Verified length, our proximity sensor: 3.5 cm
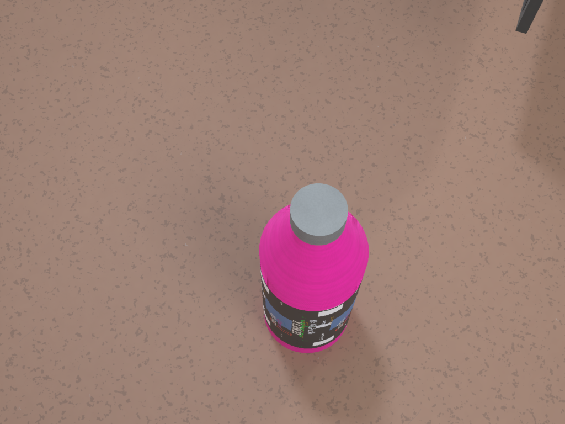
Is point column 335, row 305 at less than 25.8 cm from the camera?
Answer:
Nope.
